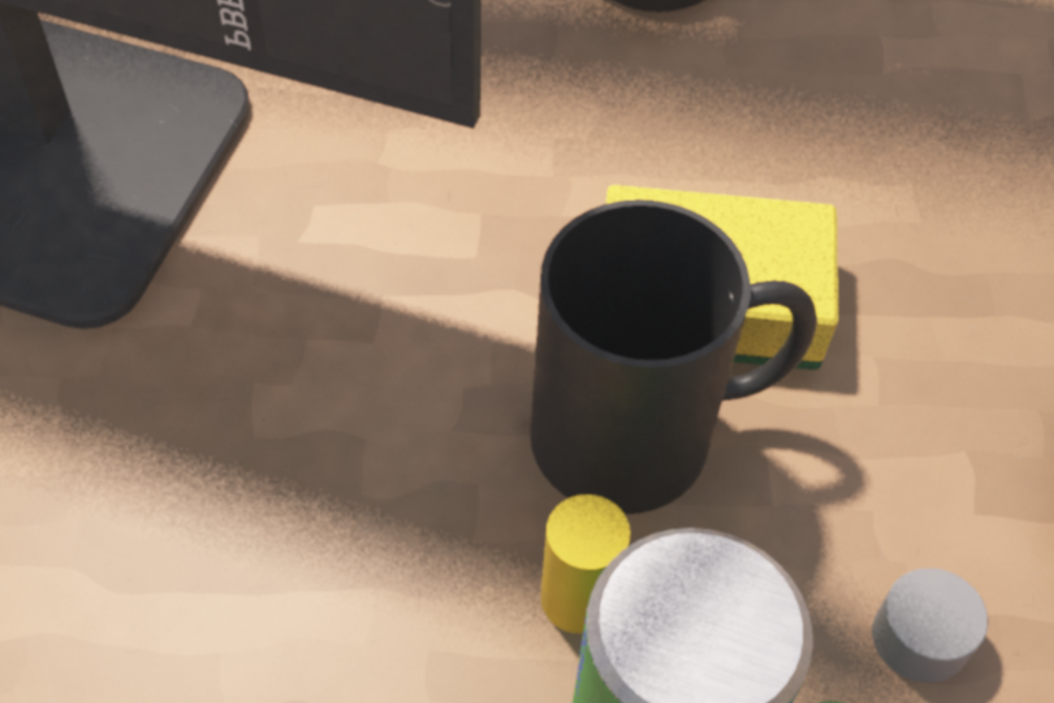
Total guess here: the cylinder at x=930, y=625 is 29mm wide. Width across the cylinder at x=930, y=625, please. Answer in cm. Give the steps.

Distance from the camera ≈ 55.5 cm
Endpoints: (886, 597), (973, 654)
Apparent size = √((973 - 886)² + (654 - 597)²) = 104 px
Focal length ≈ 1420 px
Actual size = distance from the camera × apparent size / focal length = 55.5 × 104 / 1420 = 4.1 cm
